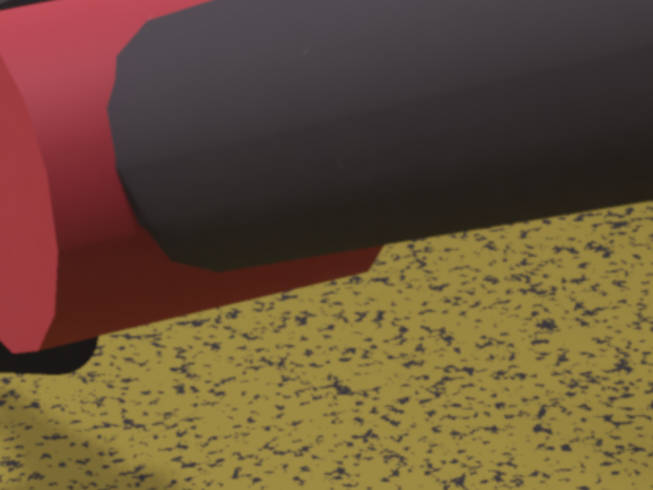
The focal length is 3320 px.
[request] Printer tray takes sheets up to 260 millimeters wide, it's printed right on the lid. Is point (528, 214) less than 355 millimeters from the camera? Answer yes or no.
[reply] no
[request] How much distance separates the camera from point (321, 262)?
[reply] around 598 millimeters
